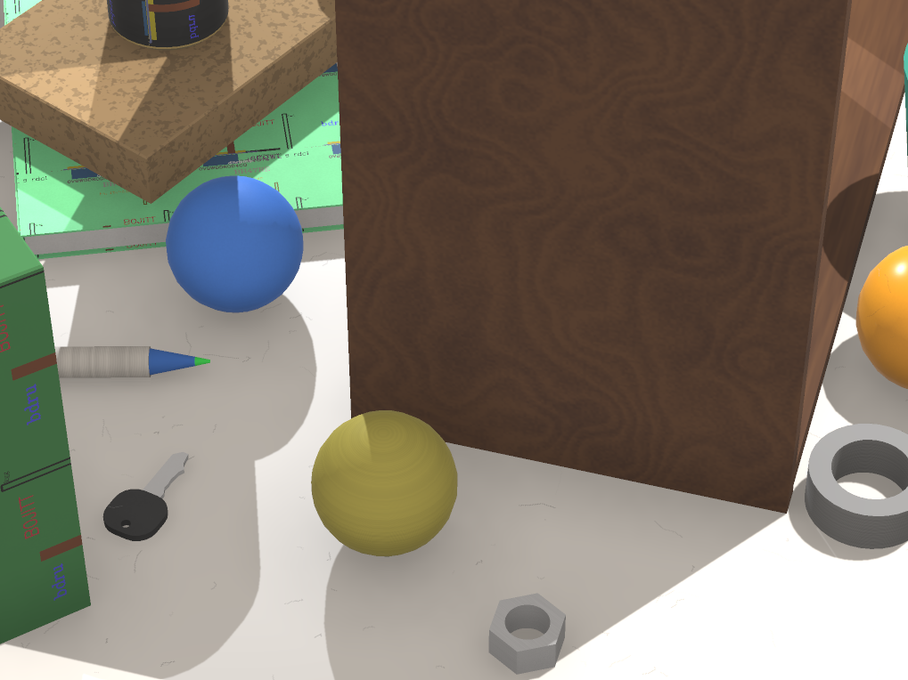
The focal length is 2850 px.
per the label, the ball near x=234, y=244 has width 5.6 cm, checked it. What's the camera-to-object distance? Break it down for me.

True size = 5.6 cm, as given
Opposite edges: (173, 274), (295, 213)
Apparent size = √((295 - 173)² + (274 - 213)²) = 136 px
Depth = focal length · true size / apparent size = 2850 · 5.6 / 136 = 117.4 cm
